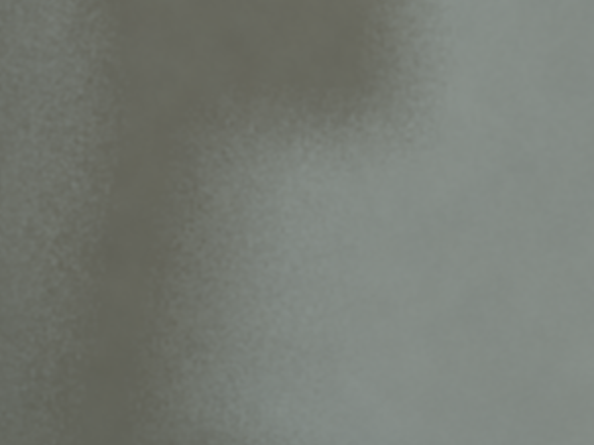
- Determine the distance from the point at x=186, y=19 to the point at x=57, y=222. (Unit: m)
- around 0.033 metres
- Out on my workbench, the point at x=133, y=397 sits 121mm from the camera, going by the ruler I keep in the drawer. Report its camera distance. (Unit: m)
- 0.121 metres
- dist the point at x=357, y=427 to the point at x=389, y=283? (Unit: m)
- around 0.025 metres
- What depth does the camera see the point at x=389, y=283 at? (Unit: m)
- around 0.107 metres
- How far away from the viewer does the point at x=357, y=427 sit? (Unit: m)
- around 0.118 metres
